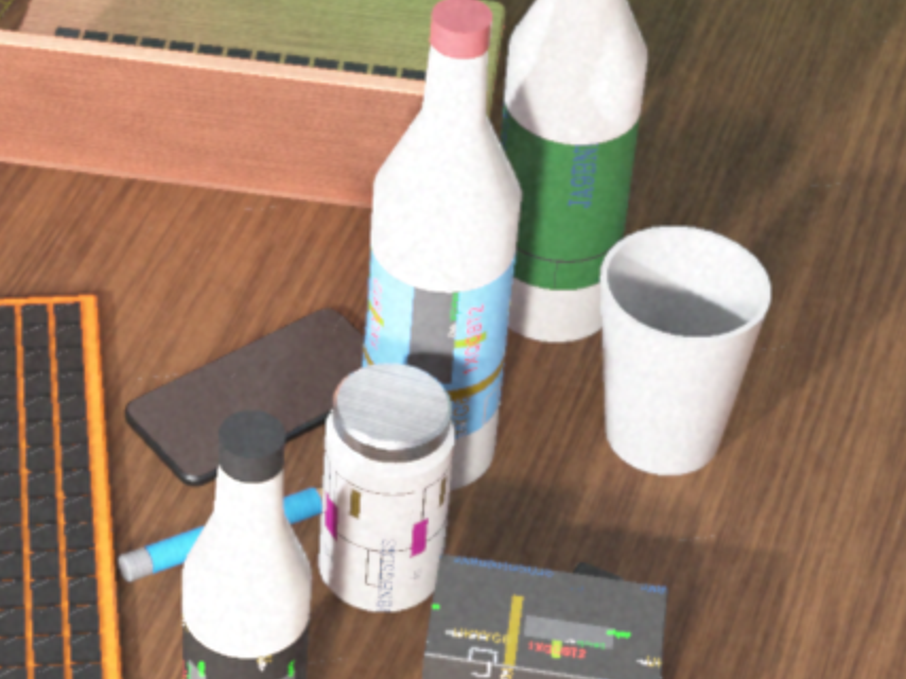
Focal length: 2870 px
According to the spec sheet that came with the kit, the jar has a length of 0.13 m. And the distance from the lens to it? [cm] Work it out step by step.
True size ≈ 13.0 cm (your figure)
Opposite edges: (375, 610), (396, 365)
Apparent size = √((396 - 375)² + (610 - 365)²) = 246 px
Distance = focal length × true size / apparent size = 2870 × 13.0 / 246 = 151.7 cm
